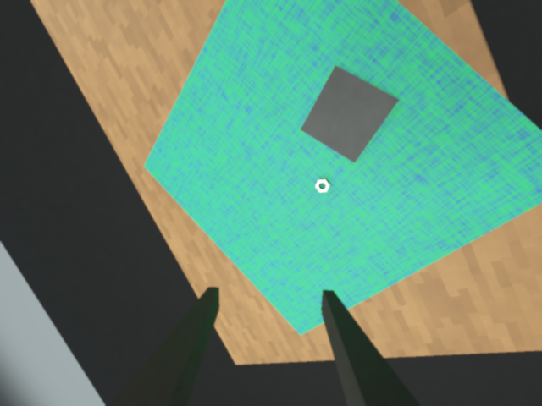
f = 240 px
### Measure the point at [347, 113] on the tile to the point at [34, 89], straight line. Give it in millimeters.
2760 millimeters

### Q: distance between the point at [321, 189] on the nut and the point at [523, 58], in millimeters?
1082 millimeters

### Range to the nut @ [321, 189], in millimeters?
330 millimeters

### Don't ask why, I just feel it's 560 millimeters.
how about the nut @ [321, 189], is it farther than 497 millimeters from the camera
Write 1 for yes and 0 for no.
0

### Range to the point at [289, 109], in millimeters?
322 millimeters

